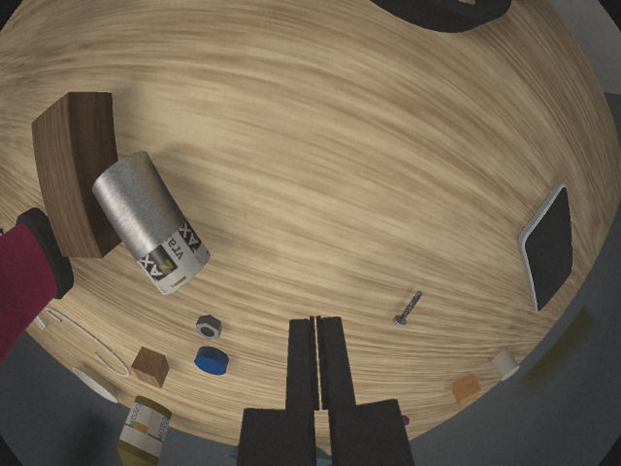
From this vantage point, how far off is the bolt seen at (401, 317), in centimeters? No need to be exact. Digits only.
14

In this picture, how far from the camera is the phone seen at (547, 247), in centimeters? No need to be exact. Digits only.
11

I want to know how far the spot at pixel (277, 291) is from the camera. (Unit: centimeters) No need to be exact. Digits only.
13

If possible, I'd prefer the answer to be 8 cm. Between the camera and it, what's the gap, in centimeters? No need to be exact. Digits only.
13

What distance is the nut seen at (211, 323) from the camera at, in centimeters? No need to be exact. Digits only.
13

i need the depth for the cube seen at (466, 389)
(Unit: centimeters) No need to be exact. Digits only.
19

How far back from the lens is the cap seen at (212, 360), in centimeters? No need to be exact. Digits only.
14

